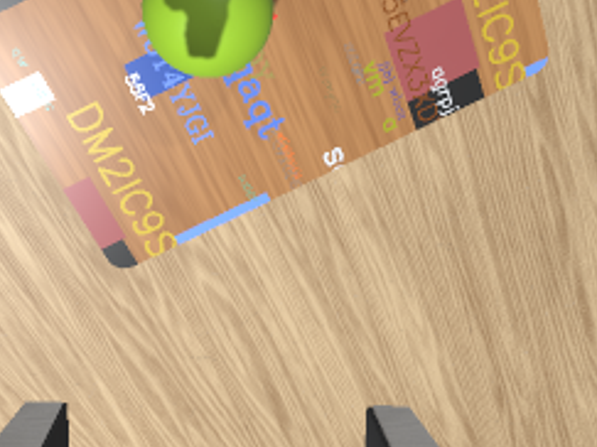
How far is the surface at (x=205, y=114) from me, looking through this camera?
The z-distance from the camera to the surface at (x=205, y=114) is 33.2 cm.
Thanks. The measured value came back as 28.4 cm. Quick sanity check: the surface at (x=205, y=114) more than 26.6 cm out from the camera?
yep
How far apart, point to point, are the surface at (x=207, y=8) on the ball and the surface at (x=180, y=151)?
The straight-line distance between the surface at (x=207, y=8) on the ball and the surface at (x=180, y=151) is 8.6 cm.
